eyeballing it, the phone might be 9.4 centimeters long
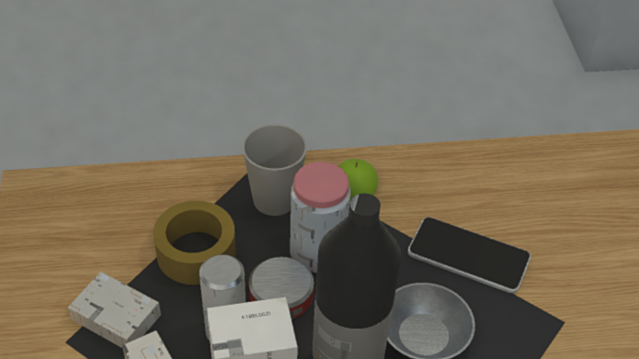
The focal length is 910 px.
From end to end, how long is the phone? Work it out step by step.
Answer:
Distance from the camera ~ 124.7 cm
Edge pixels: (415, 234), (524, 273)
Apparent span = sqrt((524 - 415)**2 + (273 - 234)**2) = 116 px
Real span = distance from the camera * apparent span / focal length = 124.7 * 116 / 910 = 15.9 cm
